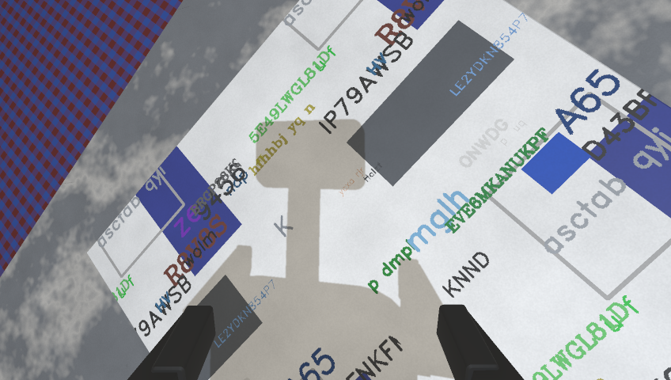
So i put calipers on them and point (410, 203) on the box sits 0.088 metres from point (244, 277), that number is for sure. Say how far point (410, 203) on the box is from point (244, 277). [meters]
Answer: Measured point to point, point (410, 203) on the box and point (244, 277) are 0.088 metres apart.
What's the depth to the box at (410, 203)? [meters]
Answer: The z-distance from the camera to the box at (410, 203) is 0.17 metres.
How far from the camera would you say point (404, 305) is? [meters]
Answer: Point (404, 305) has a depth from the camera of 0.165 metres.
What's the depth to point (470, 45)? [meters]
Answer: The distance between the lens and point (470, 45) is 0.171 metres.
